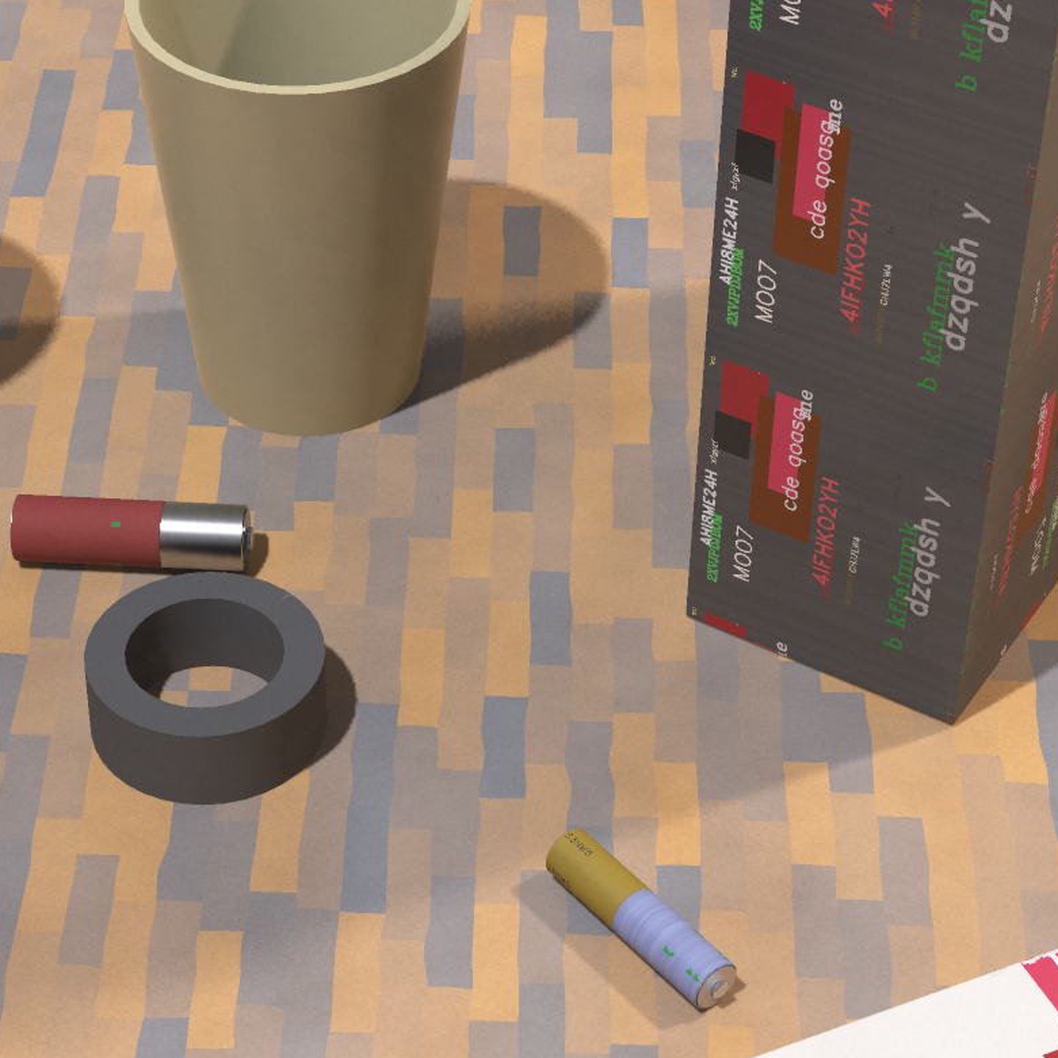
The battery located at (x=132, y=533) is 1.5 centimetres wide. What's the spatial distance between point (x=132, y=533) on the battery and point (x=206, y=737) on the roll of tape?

around 7.6 centimetres

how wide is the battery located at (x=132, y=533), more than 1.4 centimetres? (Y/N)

Y

